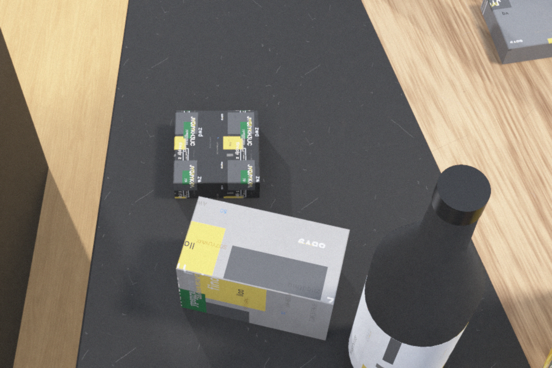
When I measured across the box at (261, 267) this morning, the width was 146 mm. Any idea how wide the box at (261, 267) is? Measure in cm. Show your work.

True span ≈ 14.6 cm (your figure)
No estimate is needed, so the answer is 14.6 cm.
